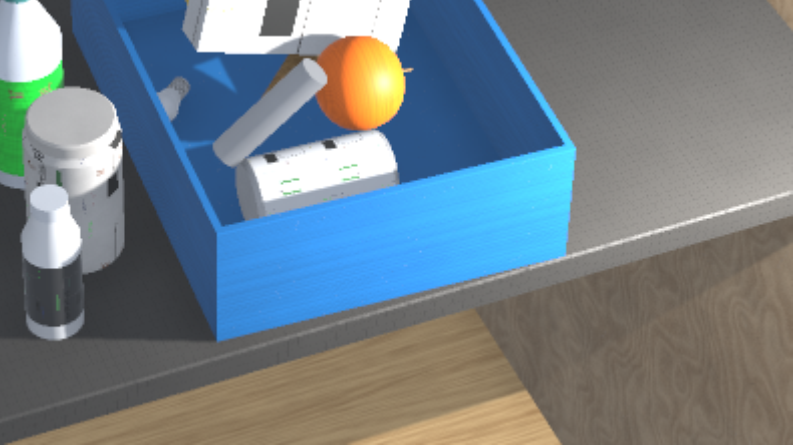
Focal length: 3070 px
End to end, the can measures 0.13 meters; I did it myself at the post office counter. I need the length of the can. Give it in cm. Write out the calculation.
Actual size = 13.0 cm (as stated)
There's nothing to calculate: the length is 13.0 cm.
